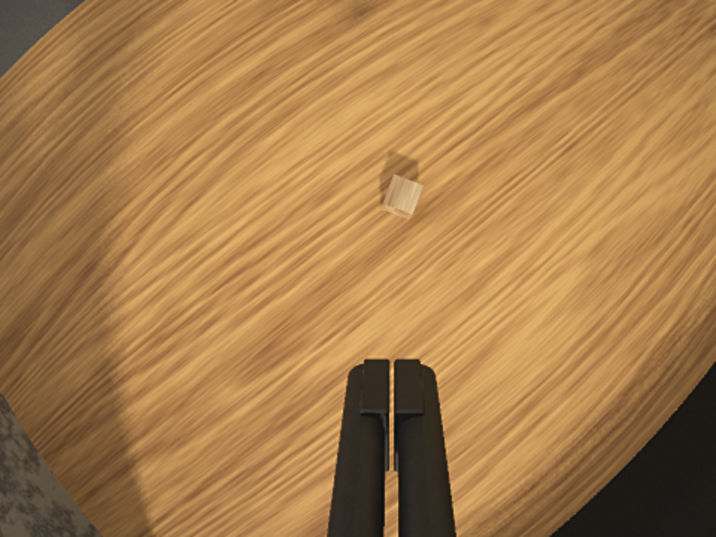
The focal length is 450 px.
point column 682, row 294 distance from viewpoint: 36cm
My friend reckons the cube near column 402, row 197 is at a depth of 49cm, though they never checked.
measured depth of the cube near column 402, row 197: 34cm
